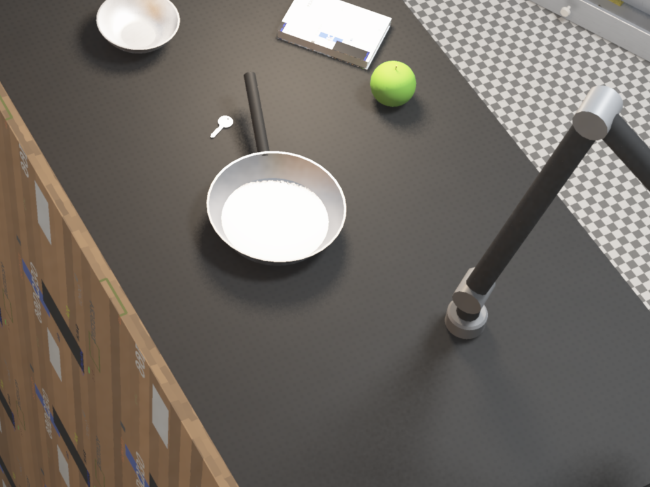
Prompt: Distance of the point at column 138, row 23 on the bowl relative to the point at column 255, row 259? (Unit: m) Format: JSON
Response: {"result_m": 0.6}

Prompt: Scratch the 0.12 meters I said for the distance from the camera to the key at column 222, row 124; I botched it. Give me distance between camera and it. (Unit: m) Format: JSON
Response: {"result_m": 2.96}

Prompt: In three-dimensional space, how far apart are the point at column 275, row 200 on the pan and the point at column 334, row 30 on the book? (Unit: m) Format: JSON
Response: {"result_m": 0.42}

